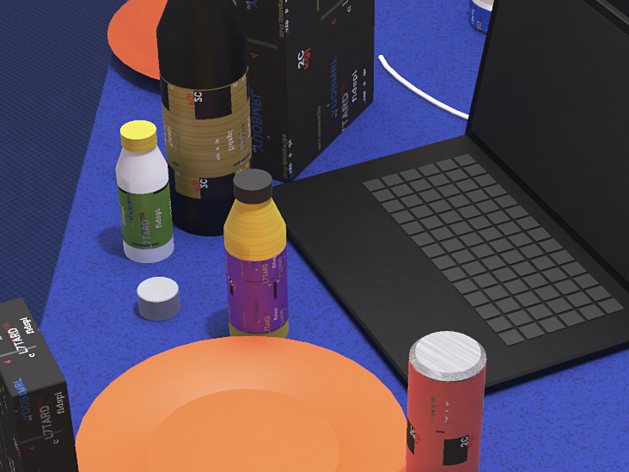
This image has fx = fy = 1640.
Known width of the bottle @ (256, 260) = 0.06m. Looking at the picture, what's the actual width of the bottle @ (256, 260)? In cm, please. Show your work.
Physical span ≈ 6.0 cm, as given
So the width is 6.0 cm.
